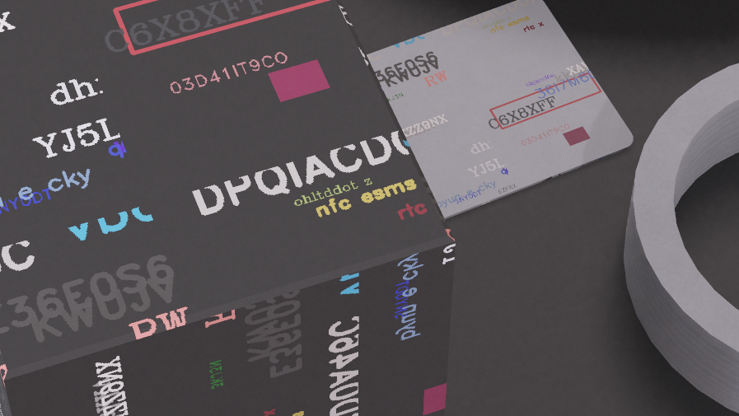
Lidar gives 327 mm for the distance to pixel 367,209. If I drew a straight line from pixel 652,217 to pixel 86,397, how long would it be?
It comes to 254 mm.
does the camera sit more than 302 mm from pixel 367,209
Yes.
